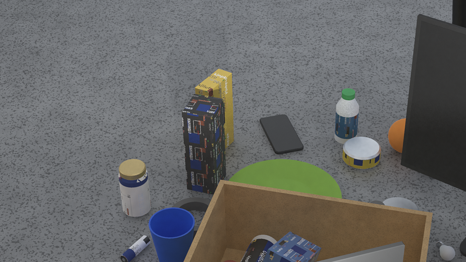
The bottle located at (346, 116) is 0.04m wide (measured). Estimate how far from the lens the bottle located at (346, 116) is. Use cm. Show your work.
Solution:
Real size = 4.0 cm, as given
Opposite edges: (335, 115), (358, 116)
Size in the image = sqrt((358 - 335)**2 + (116 - 115)**2) = 23 px
Focal length ~ 880 px
Distance from the camera = focal length * real size / size in the image = 880 * 4.0 / 23 = 153.0 cm
